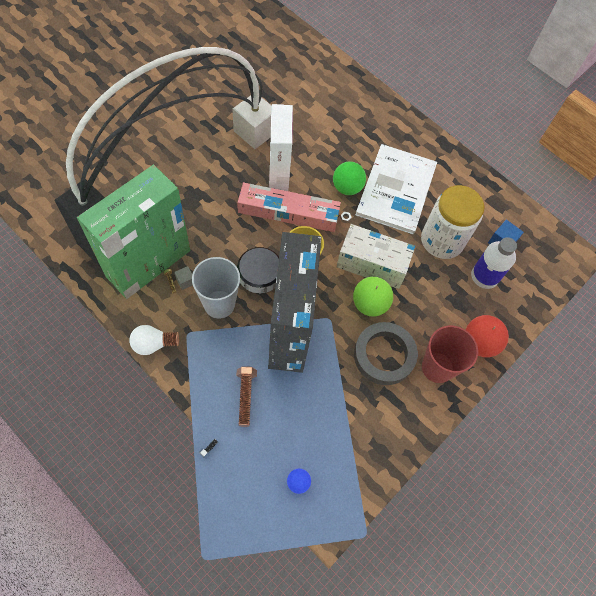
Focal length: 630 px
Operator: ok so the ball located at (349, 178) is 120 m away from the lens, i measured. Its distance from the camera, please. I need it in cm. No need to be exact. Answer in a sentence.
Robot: It looks closer to 124 cm, so I'd double-check that 120 m.
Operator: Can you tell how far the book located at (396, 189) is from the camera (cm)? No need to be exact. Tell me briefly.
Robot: Roughly 130 cm.
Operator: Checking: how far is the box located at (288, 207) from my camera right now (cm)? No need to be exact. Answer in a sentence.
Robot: It's 123 cm away.
